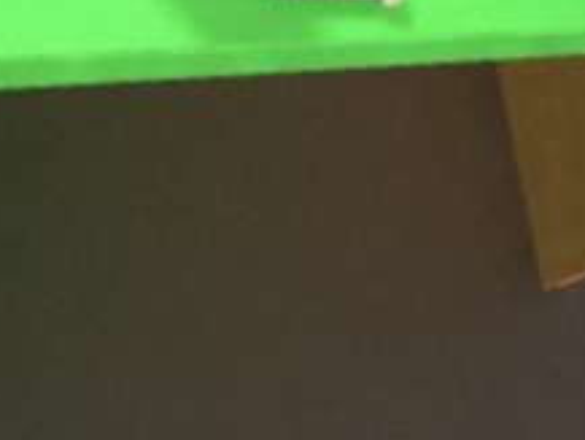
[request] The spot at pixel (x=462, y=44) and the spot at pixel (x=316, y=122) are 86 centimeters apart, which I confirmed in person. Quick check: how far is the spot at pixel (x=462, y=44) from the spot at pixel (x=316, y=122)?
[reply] 86 centimeters.
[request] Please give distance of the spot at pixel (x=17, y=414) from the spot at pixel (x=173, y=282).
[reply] 22.3 centimeters.
